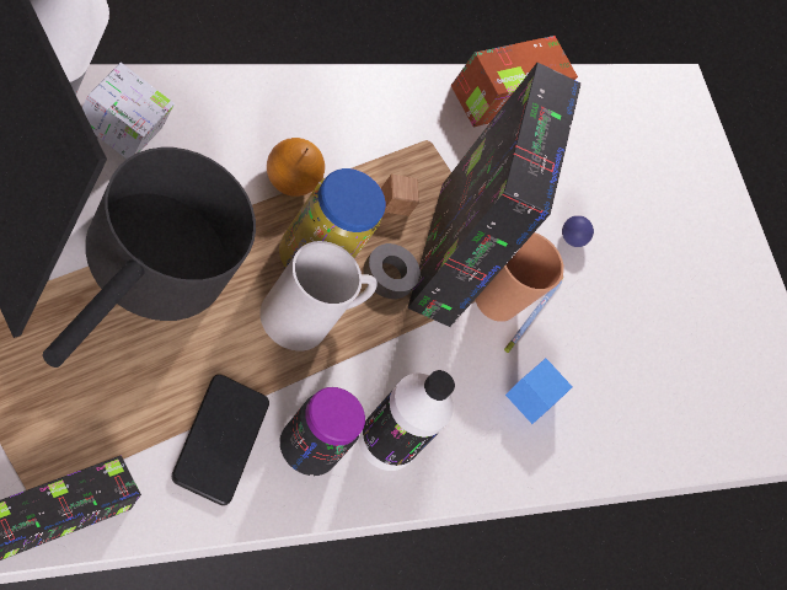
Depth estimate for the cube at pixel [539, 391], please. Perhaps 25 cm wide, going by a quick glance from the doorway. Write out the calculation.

Physical span: about 6.3 cm
Endpoints: (519, 408), (559, 372)
Span in pixels = sqrt((559 - 519)^2 + (408 - 372)^2) = 54 px
Focal length: about 1870 px
Depth = focal length * physical span / span in pixels = 1870 * 6.3 / 54 = 218.2 cm
